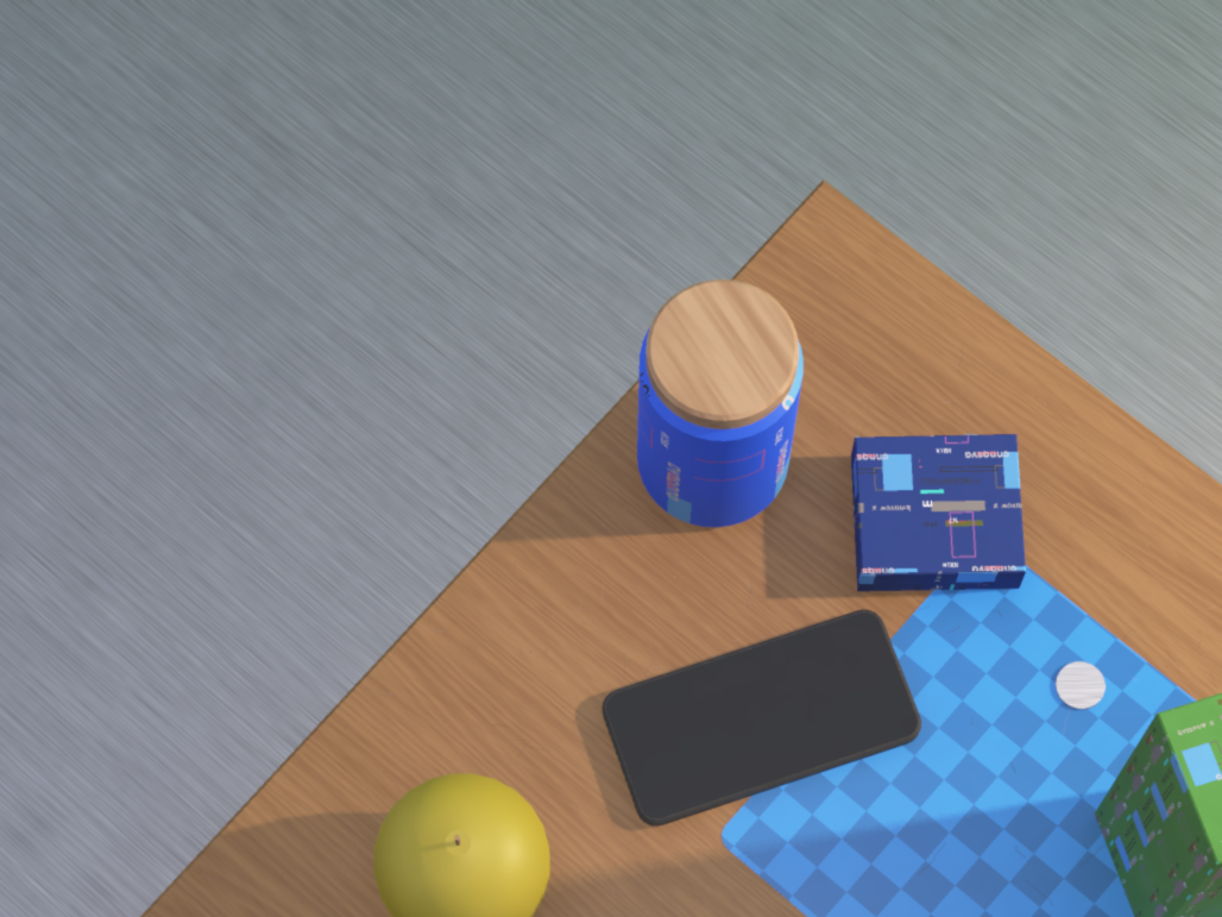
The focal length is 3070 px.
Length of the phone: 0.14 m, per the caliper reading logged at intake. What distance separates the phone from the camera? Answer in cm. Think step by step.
Real size = 14.0 cm (from the question)
Endpoints: (620, 763), (901, 670)
Size in the image = √((901 - 620)² + (763 - 670)²) = 296 px
Distance from the camera = focal length × real size / size in the image = 3070 × 14.0 / 296 = 145.2 cm
